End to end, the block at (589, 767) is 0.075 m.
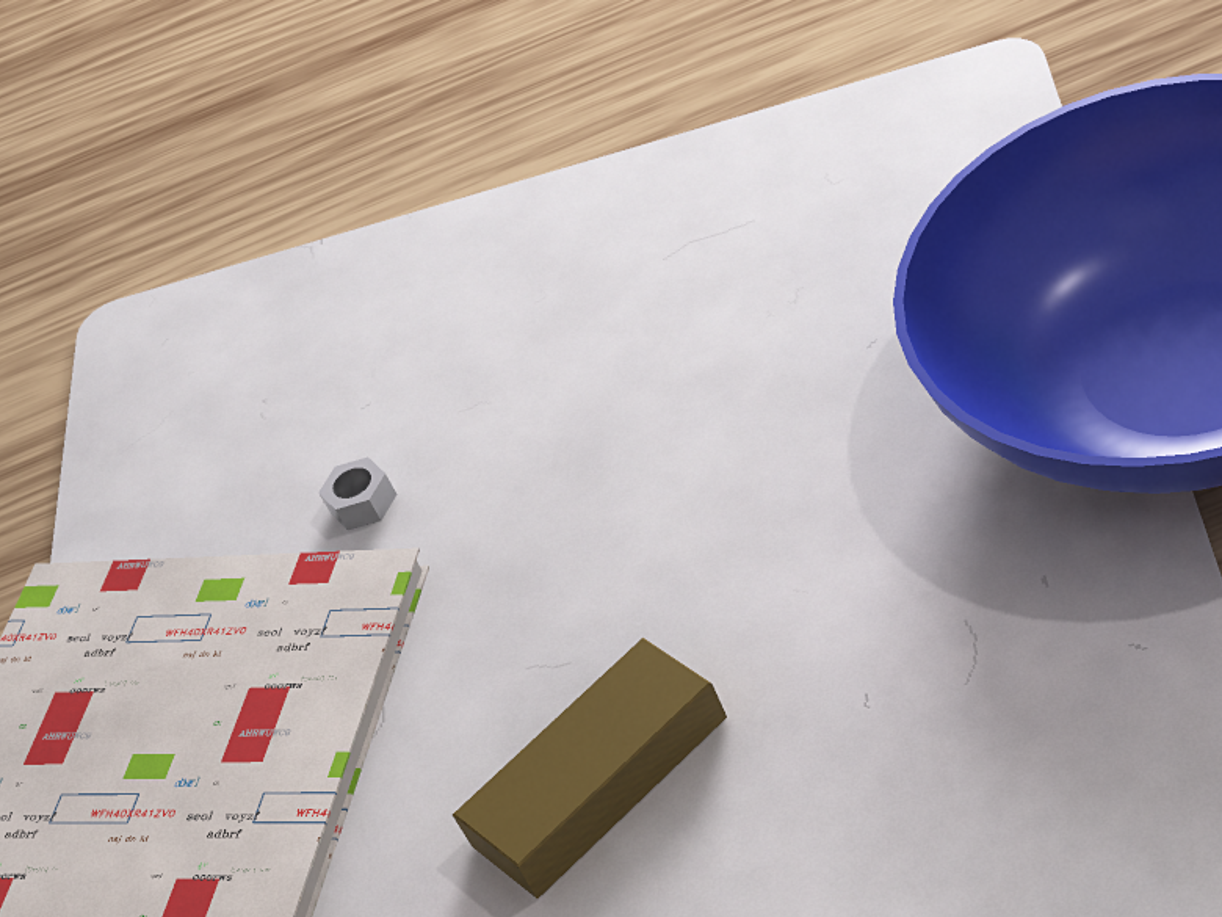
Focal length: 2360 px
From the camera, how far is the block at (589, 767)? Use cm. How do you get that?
True size = 7.5 cm (given)
Edge pixels: (491, 860), (690, 669)
Apparent size = √((690 − 491)² + (860 − 669)²) = 276 px
Depth = focal length × true size / apparent size = 2360 × 7.5 / 276 = 64.1 cm
